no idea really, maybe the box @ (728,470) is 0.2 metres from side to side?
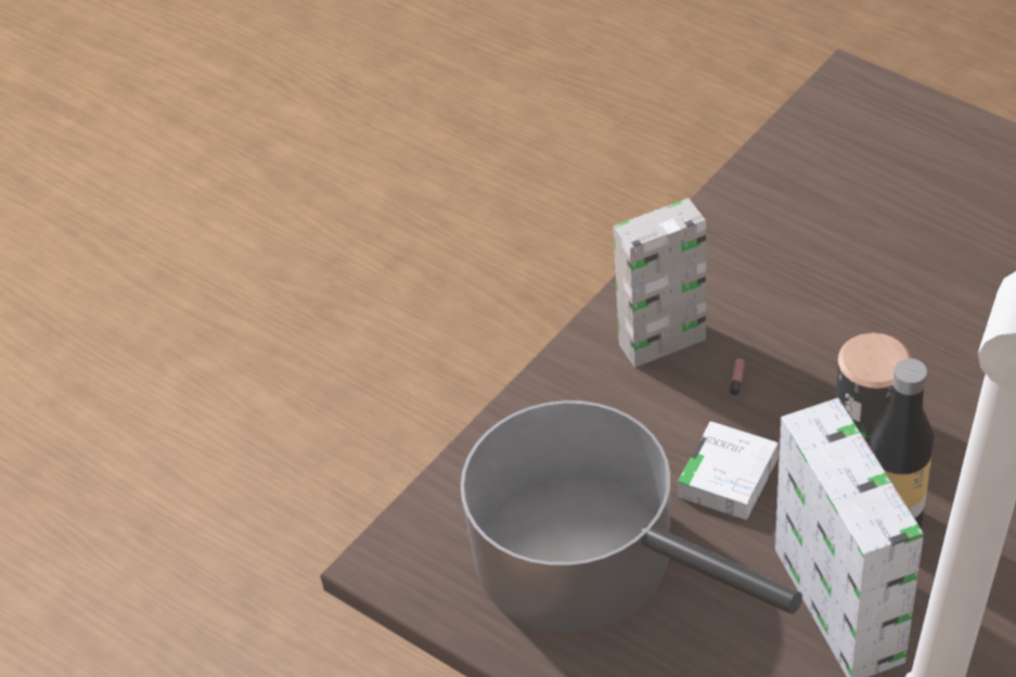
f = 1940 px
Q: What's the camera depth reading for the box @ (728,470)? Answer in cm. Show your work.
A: Actual size ≈ 8.0 cm
Edge pixels: (691, 457), (764, 482)
Apparent size = √((764 − 691)² + (482 − 457)²) = 77 px
Distance from the camera = focal length × actual size ÷ apparent size = 1940 × 8.0 ÷ 77 = 201.6 cm
